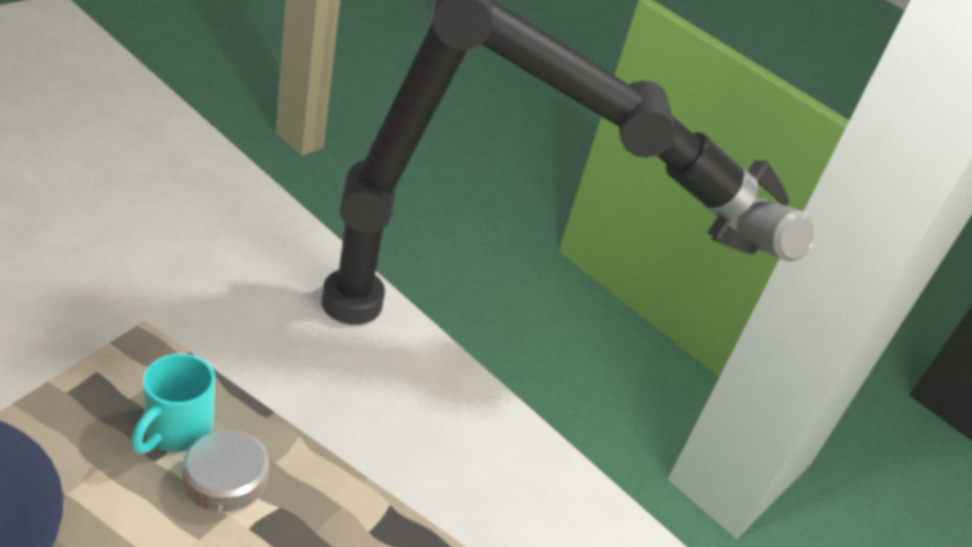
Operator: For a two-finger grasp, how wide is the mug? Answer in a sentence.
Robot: Measured across, the mug comes to 0.068 meters.
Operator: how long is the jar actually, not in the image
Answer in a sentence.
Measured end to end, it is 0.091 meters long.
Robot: The true length of the jar, not its pixel size, is 0.091 meters.
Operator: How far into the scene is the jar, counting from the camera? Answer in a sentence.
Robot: The range from the camera to the jar is 1.175 meters.
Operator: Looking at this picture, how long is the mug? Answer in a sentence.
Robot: The true length of the mug, not its pixel size, is 0.1 meters.
